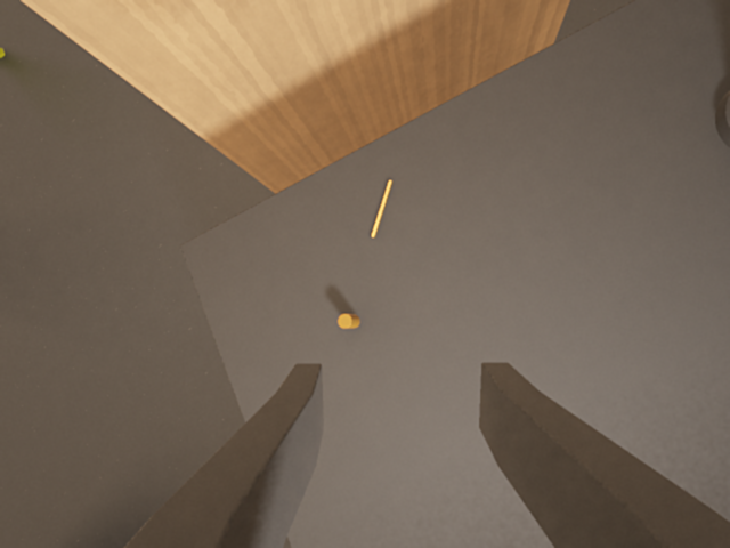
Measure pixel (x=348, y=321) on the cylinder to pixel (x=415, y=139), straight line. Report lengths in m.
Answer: About 0.238 meters.
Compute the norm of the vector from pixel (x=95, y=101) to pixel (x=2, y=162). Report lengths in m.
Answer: About 0.528 meters.
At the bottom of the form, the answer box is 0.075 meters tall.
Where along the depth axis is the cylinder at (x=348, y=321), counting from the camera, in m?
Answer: About 0.443 meters.
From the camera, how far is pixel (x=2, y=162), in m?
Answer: About 1.821 meters.
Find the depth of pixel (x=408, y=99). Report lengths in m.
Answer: About 1.048 meters.
